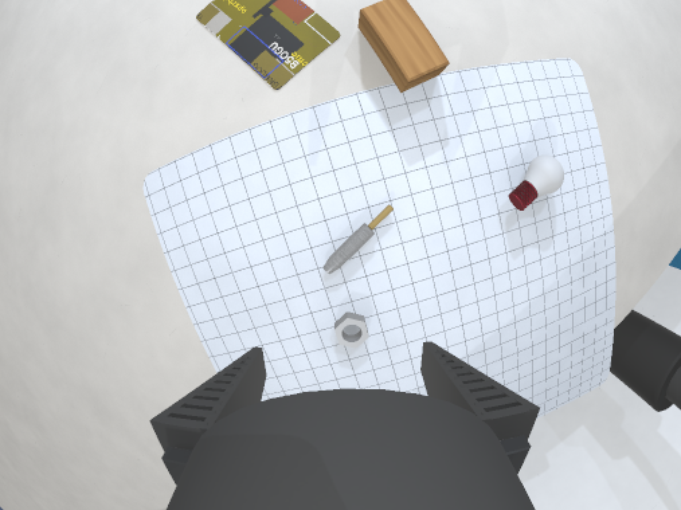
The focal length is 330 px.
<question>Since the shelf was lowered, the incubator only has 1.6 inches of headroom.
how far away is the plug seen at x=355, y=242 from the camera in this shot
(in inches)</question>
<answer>7.3</answer>
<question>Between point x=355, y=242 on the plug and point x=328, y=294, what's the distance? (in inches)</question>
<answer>1.6</answer>
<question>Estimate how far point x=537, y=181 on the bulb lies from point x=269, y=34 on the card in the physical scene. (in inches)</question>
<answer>7.3</answer>
